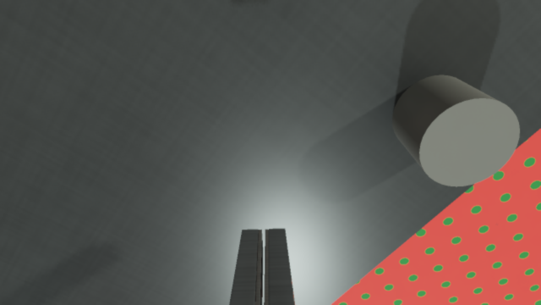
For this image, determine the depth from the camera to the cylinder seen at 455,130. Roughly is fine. 14 centimeters
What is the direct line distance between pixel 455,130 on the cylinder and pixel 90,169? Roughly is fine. 18 centimeters
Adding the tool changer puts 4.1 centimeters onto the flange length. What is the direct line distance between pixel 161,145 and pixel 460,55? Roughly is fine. 16 centimeters
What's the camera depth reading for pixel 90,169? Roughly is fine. 19 centimeters
